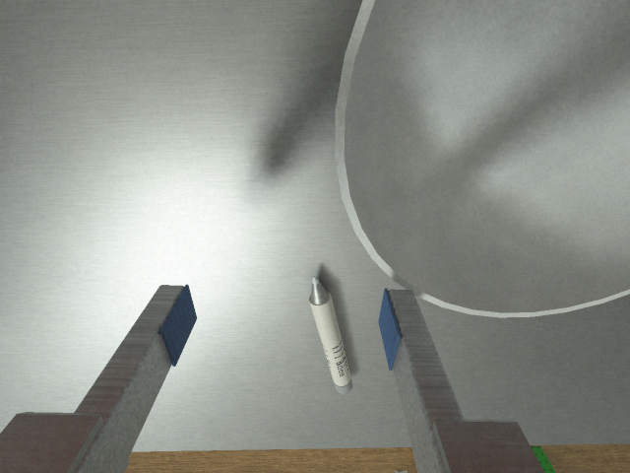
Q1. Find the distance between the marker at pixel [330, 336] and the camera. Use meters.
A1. 0.196m or so.

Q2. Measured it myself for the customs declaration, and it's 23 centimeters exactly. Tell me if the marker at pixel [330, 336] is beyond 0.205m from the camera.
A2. yes

